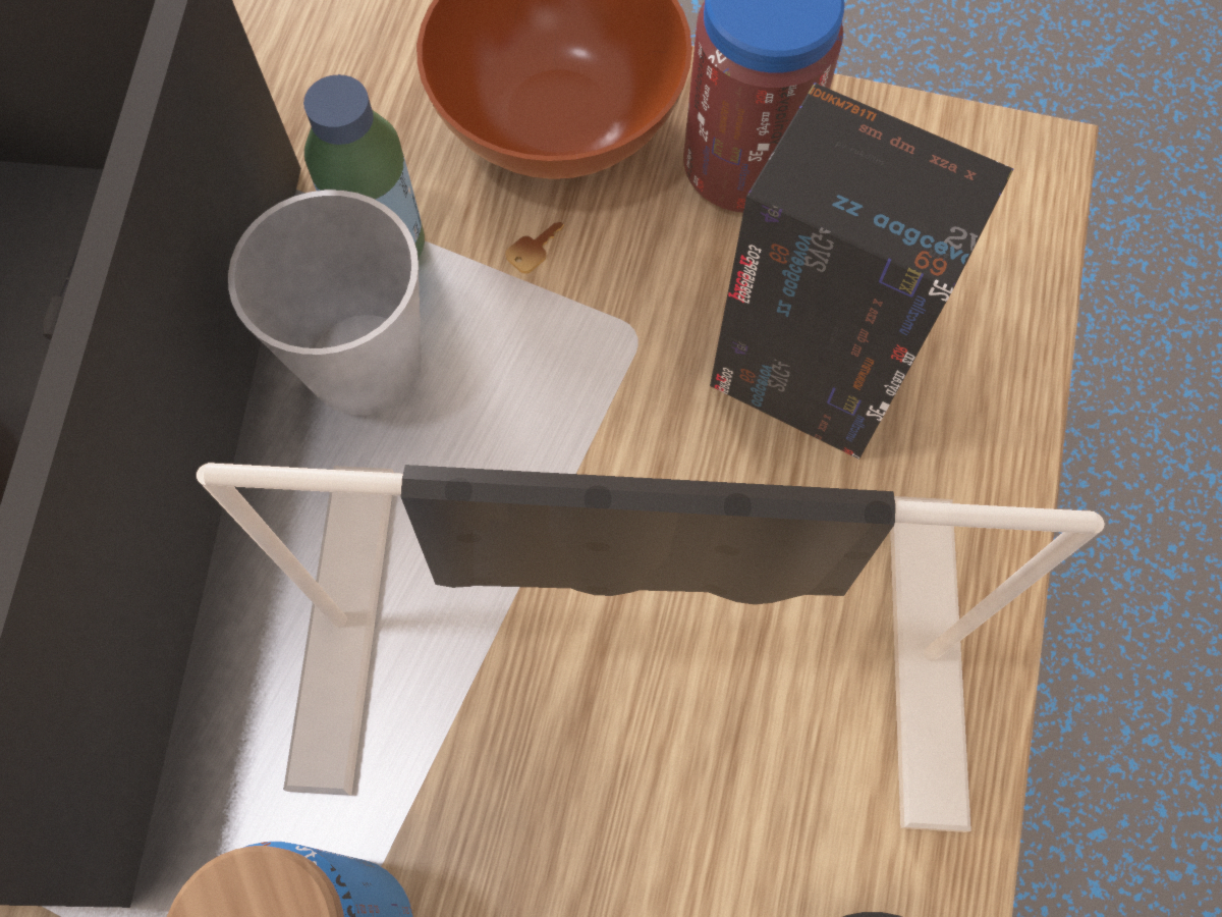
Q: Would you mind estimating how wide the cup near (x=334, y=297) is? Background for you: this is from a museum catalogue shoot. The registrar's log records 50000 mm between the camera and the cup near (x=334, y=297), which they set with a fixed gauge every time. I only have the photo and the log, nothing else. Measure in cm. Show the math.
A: 50000 mm can't be right, so I'll go by the picture.
Depth ≈ 56.7 cm
Endpoints: (263, 213), (420, 369)
Apparent size = √((420 − 263)² + (369 − 213)²) = 221 px
Focal length ≈ 1150 px
Real size = depth × apparent size / focal length = 56.7 × 221 / 1150 = 10.9 cm
